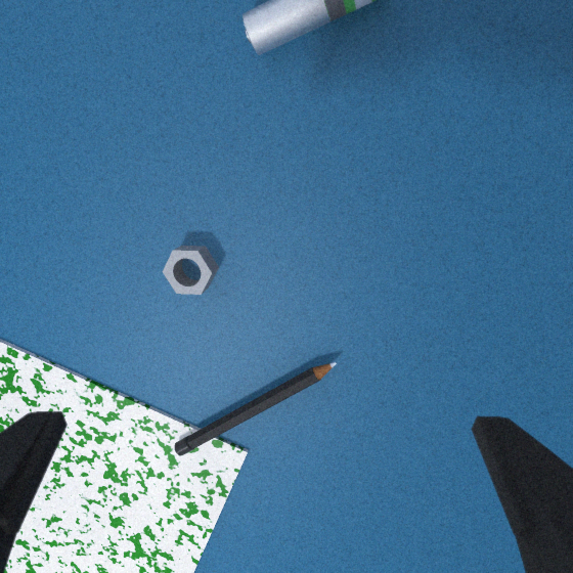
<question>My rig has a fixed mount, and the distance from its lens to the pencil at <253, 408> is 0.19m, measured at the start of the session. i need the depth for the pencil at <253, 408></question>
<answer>That's 0.19m.</answer>
